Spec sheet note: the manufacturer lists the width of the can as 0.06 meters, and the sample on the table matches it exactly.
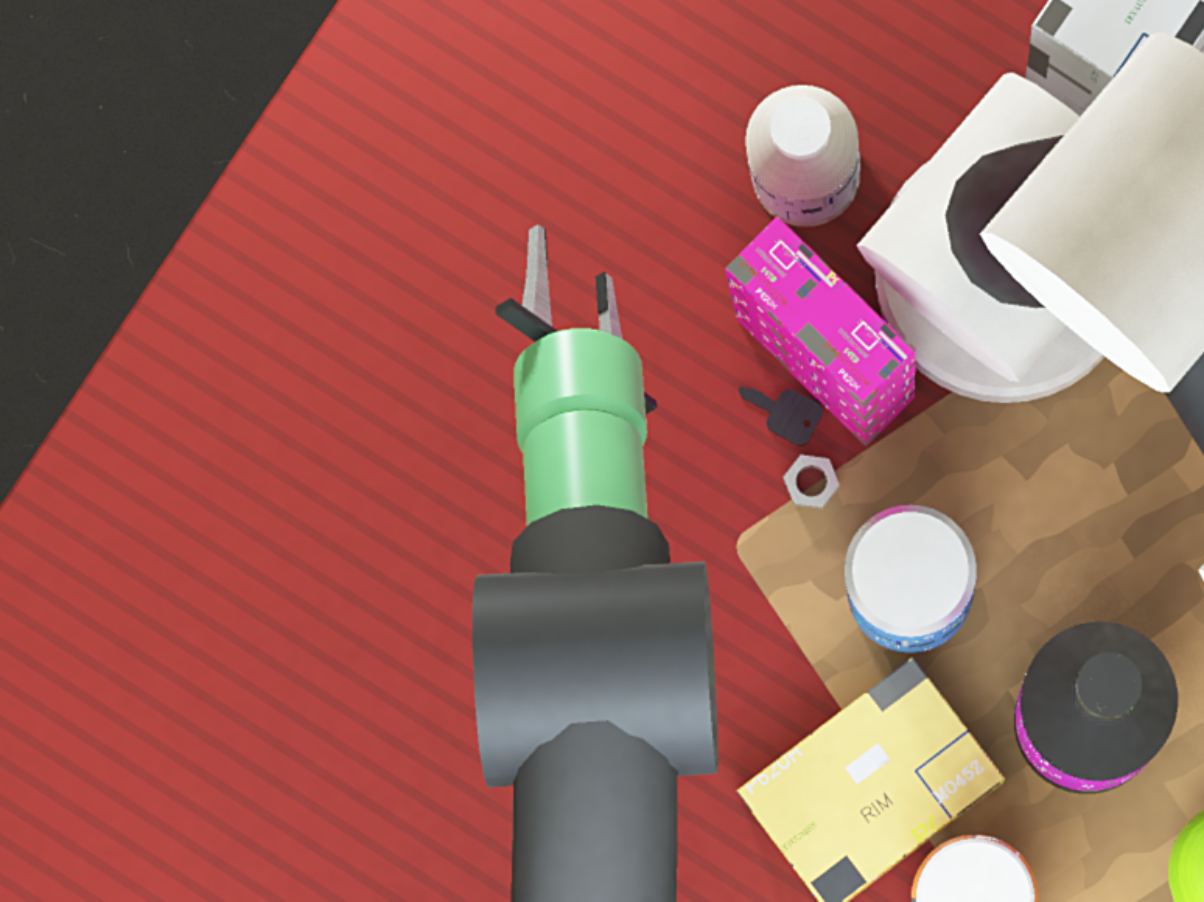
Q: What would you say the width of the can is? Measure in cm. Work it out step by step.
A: Actual size ≈ 6.0 cm (as stated)
Answer: 6.0 cm
